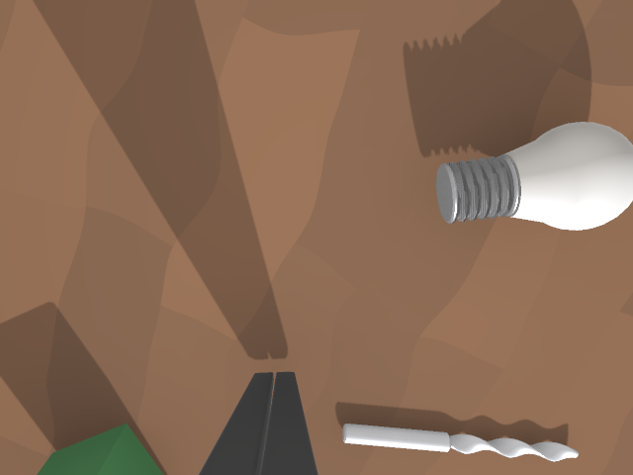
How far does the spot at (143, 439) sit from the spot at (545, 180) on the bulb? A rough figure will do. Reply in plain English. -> Looks like 16 cm.
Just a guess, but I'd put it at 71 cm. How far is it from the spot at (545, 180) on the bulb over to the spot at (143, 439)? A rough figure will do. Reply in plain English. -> My estimate is 16 cm.
